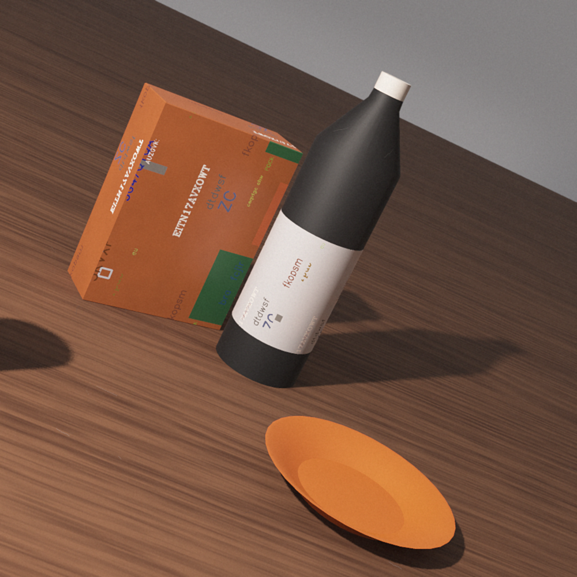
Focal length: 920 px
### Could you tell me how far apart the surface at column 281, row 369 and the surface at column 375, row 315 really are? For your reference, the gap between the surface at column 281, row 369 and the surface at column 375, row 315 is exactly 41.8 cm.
41.8 cm

